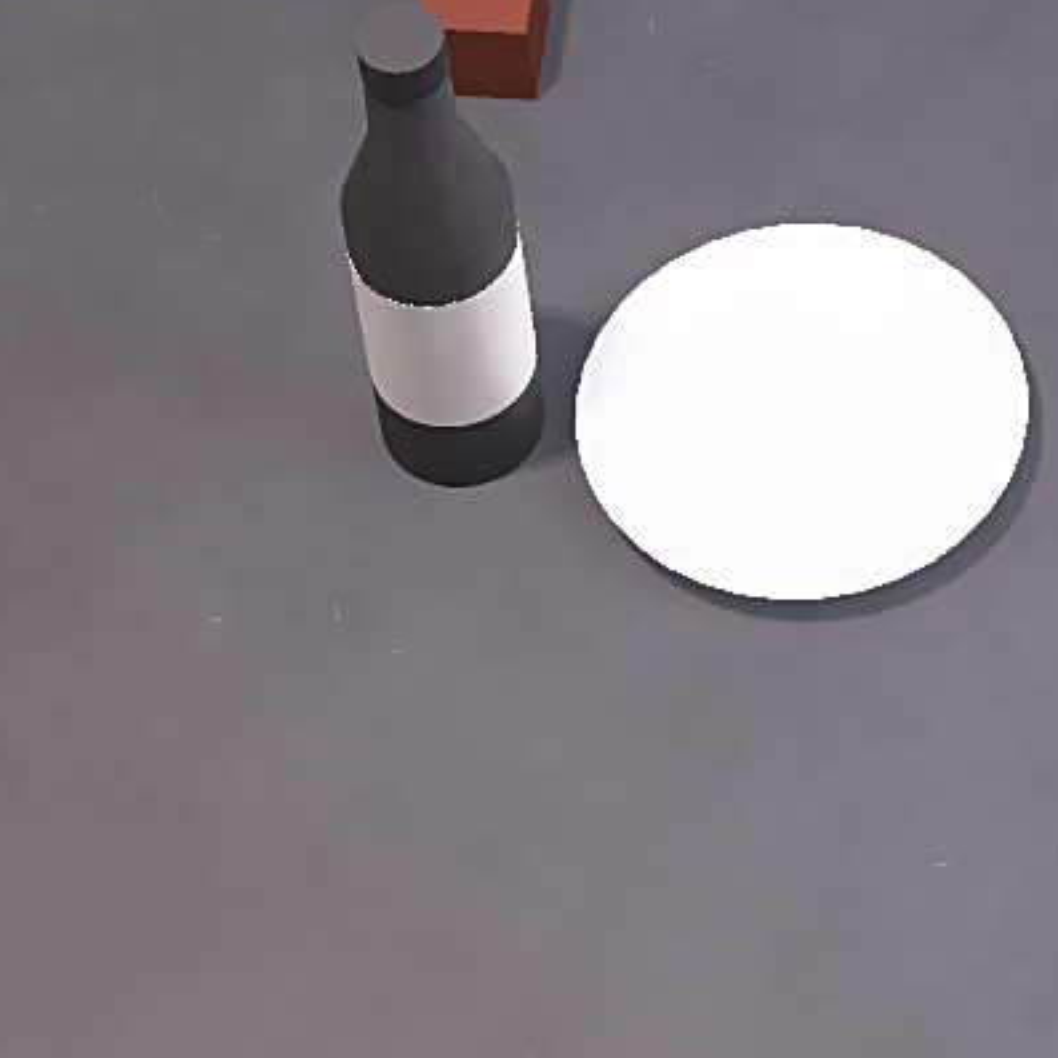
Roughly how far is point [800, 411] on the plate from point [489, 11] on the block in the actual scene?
0.2 m
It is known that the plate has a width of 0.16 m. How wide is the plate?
0.16 m
